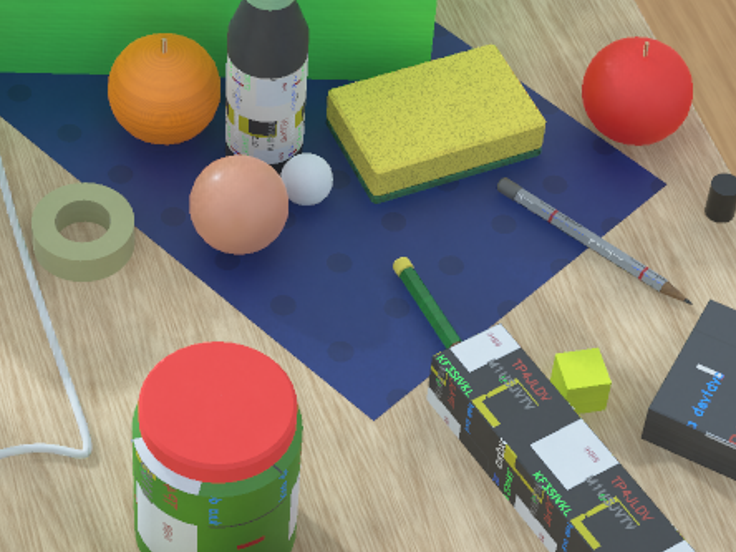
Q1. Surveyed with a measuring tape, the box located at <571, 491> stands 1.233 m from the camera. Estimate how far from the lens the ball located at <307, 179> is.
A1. 1.374 m.

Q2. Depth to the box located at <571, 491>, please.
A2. 1.233 m.

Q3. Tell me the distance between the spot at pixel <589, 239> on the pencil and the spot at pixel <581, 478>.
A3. 0.19 m.

